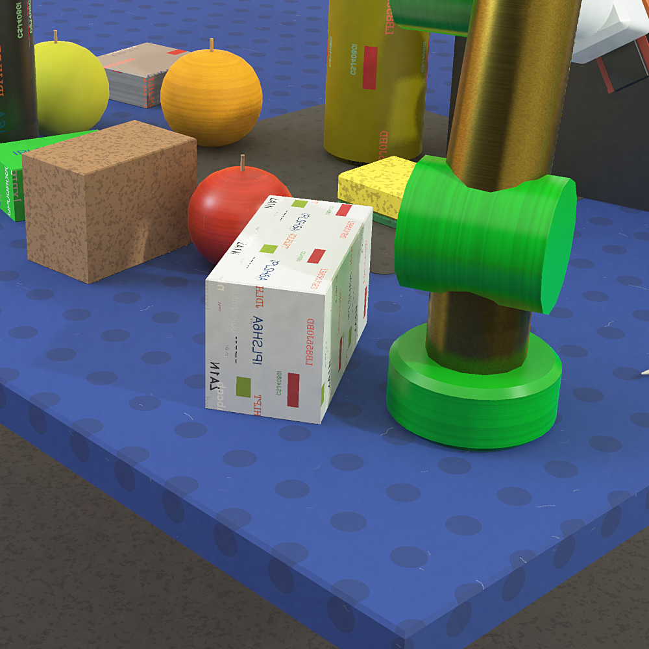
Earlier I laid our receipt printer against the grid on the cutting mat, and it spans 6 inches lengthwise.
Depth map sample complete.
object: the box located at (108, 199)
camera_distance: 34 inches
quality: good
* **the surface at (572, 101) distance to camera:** 40 inches
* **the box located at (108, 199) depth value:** 34 inches
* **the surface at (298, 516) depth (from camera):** 26 inches
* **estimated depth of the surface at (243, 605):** 68 inches
